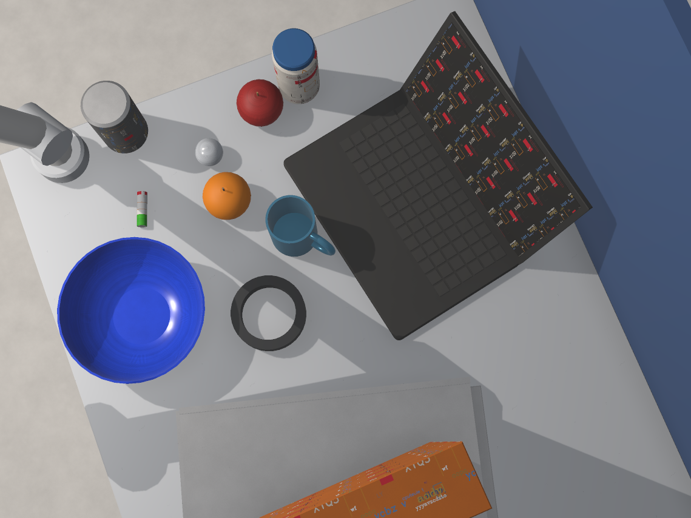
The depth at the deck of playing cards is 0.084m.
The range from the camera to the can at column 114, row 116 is 1.3m.
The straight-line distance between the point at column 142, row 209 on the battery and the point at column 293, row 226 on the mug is 0.2m.
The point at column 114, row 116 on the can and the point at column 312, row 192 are 0.3m apart.
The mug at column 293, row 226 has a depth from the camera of 1.3m.
